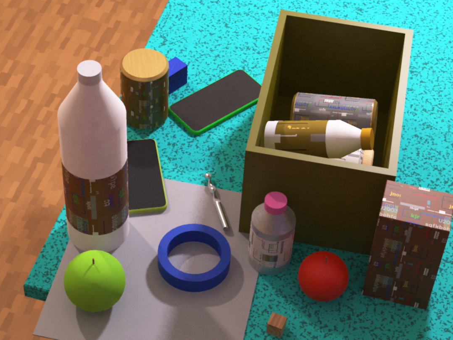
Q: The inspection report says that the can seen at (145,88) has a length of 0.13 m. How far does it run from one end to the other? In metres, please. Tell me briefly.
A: The longest visible dimension of the can seen at (145,88) is 0.13 m.
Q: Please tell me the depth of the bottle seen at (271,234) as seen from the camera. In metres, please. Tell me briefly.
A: In camera coordinates, the bottle seen at (271,234) has a depth of 1.55 m.
